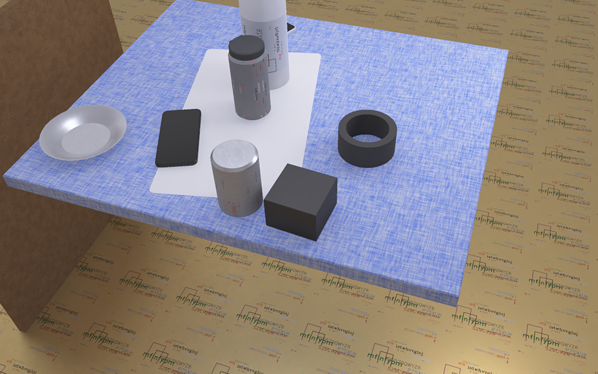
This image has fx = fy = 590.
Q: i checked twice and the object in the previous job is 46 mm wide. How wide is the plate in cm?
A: 15.8 centimetres
